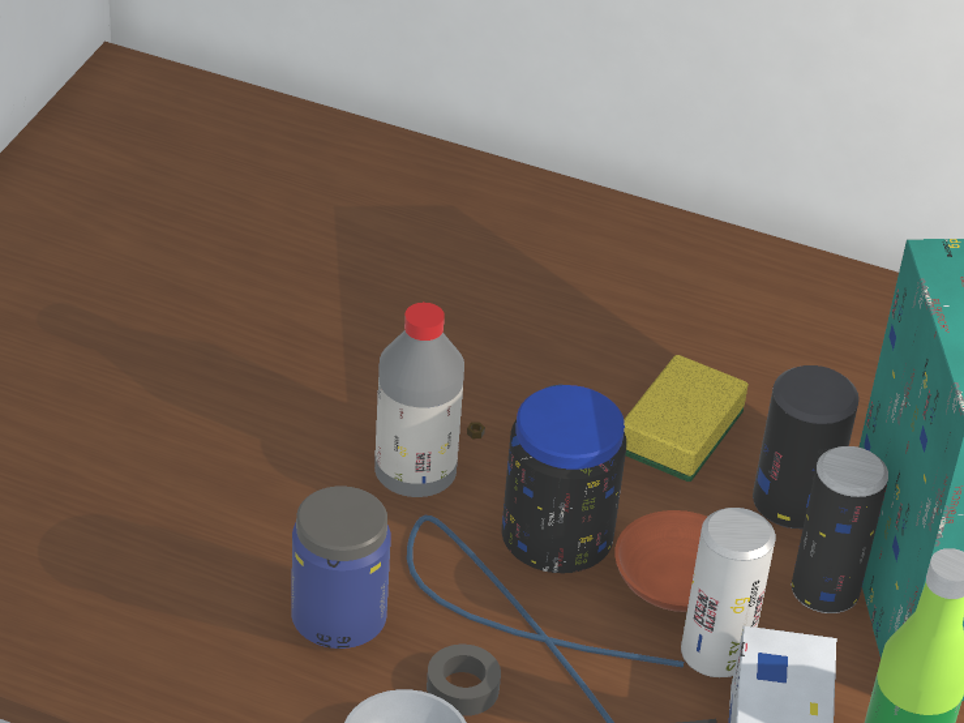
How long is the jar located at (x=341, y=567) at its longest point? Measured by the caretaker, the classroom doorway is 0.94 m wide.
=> 0.12 m.
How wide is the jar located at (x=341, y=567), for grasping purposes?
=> 0.07 m.
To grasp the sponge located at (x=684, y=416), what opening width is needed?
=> 0.08 m.
